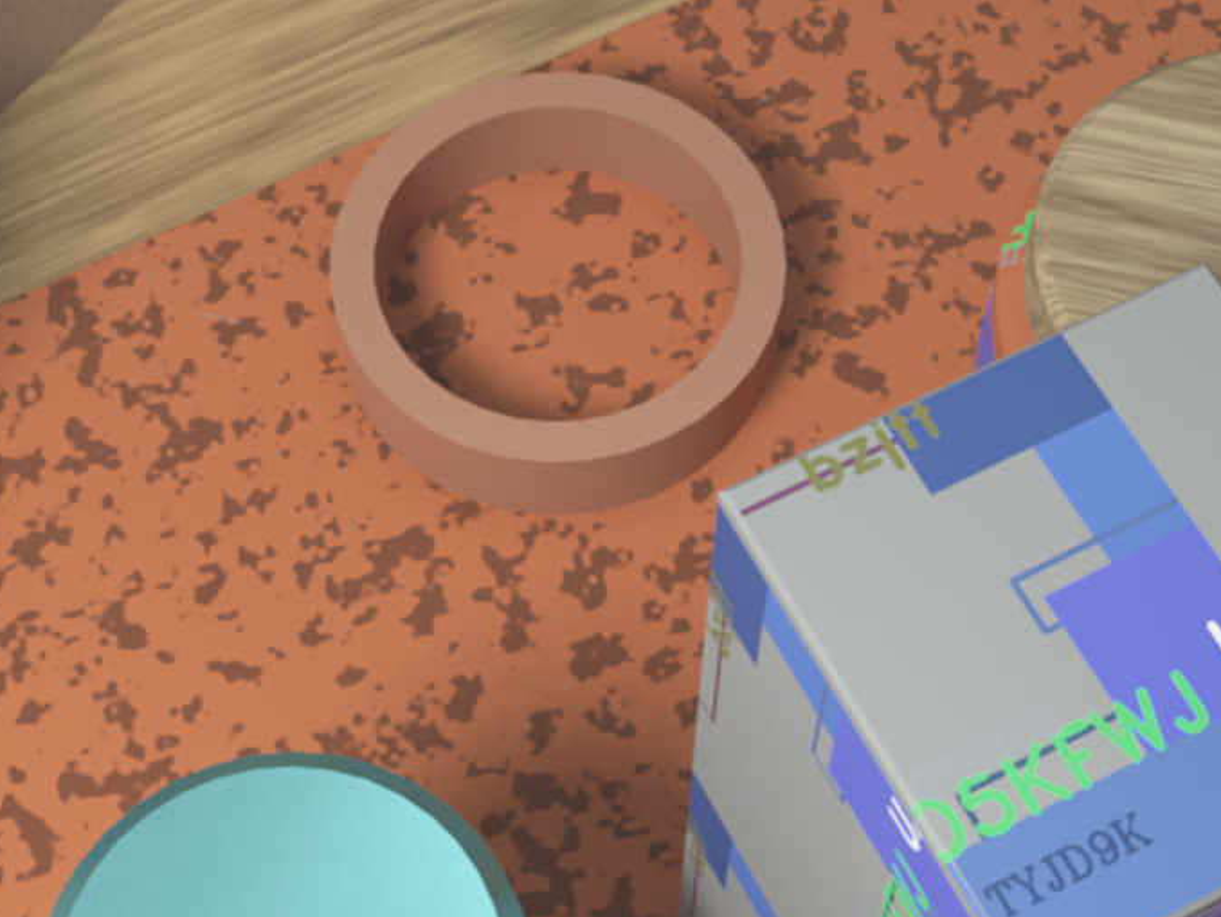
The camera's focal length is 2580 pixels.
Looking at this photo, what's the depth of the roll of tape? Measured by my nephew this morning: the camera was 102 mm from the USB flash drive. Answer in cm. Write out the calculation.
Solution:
Real size ≈ 9.2 cm
Edge pixels: (332, 293), (782, 293)
Size in pixels = 782 − 332 = 450 px
Distance from the camera = focal length × real size ÷ size in pixels = 2580 × 9.2 ÷ 450 = 52.7 cm
